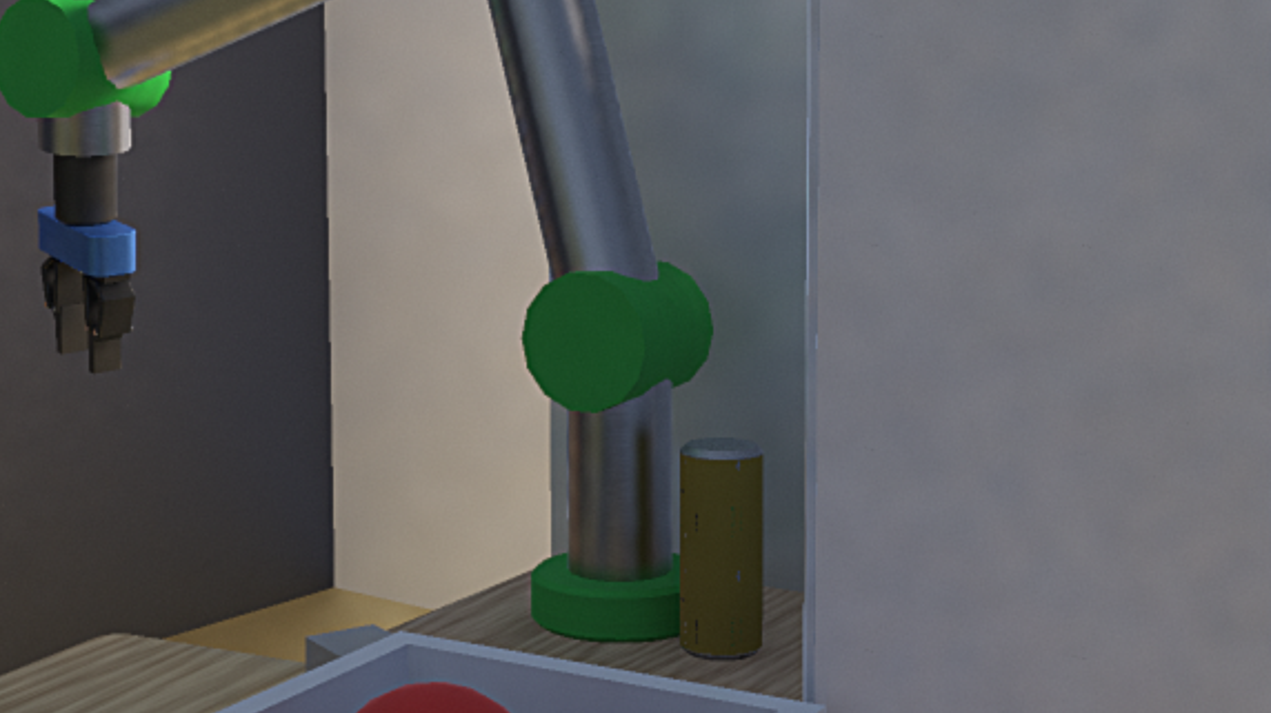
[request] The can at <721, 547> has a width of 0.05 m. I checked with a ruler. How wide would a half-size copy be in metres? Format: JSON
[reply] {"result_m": 0.025}
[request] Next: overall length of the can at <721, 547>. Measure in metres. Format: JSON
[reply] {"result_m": 0.139}
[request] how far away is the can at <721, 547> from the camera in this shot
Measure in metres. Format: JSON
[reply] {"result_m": 1.128}
